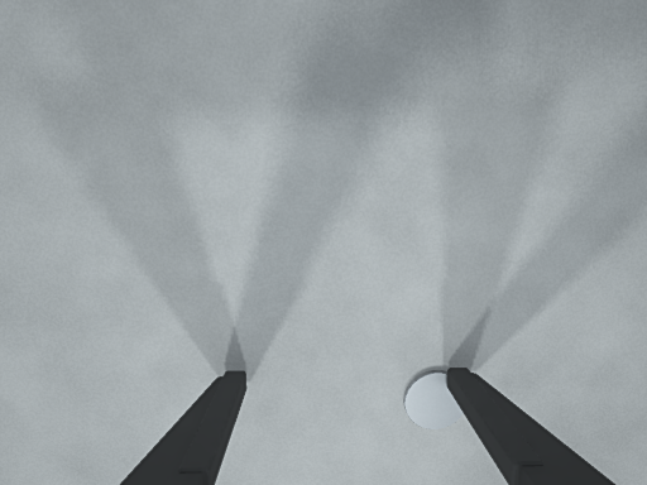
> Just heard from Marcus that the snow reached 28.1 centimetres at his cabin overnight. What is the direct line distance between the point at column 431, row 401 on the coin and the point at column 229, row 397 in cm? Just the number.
6.9
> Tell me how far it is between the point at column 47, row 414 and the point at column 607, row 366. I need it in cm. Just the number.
19.8
